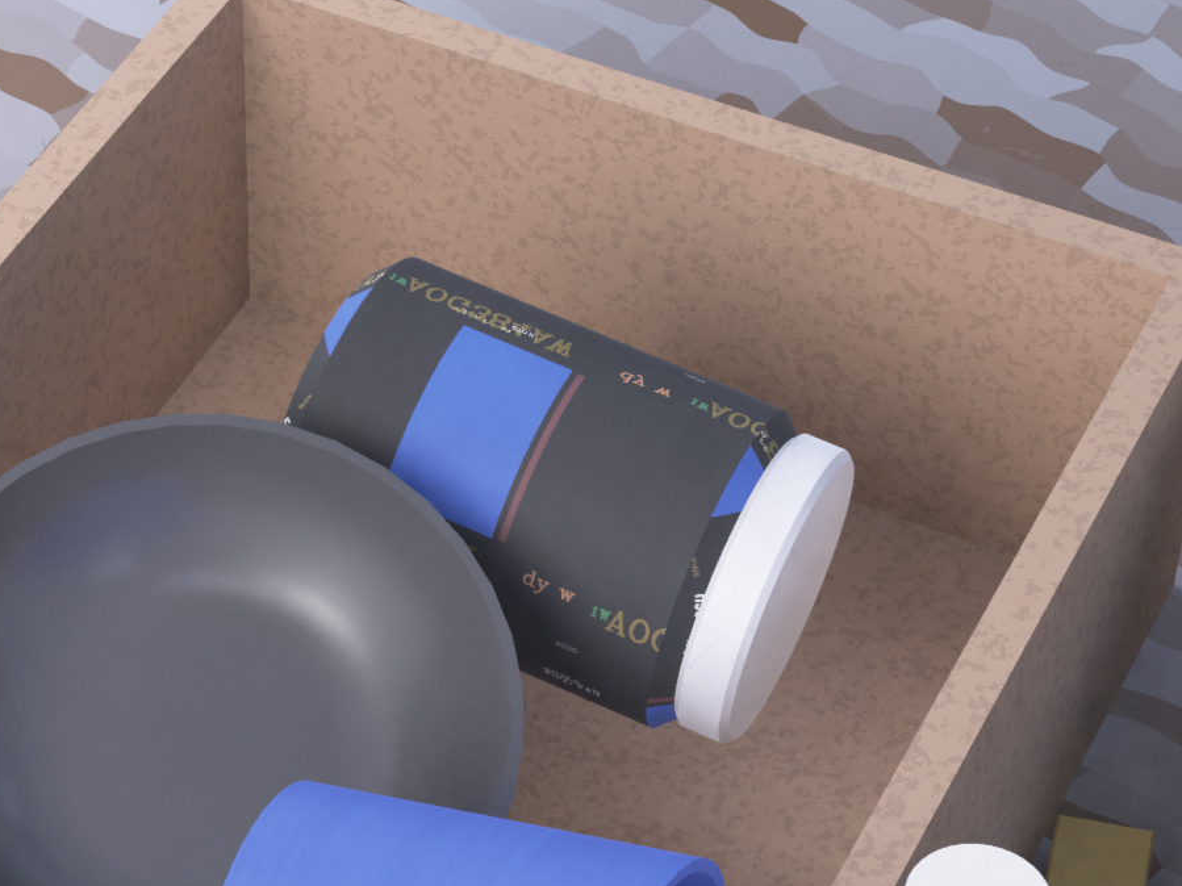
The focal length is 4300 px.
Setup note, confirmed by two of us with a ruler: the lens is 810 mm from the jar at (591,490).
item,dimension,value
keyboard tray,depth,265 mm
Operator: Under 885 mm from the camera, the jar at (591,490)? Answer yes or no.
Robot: Yes.
